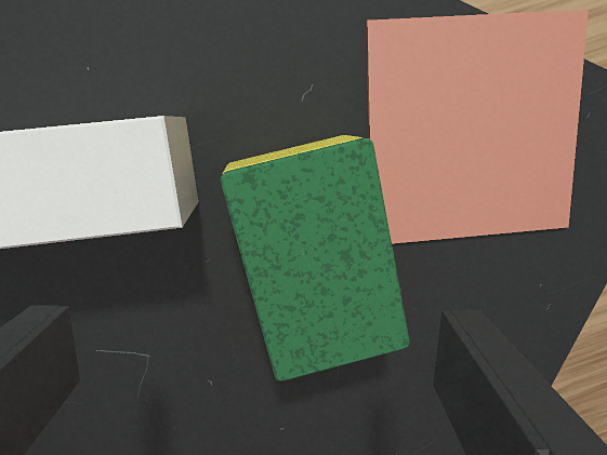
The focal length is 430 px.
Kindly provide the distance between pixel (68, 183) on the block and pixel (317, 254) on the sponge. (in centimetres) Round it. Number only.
9

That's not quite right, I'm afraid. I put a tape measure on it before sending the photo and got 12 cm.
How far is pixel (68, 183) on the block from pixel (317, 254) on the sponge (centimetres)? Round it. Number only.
12

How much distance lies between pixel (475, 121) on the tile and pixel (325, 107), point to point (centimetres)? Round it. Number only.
9

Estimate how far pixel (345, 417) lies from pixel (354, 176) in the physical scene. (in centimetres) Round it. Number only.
19

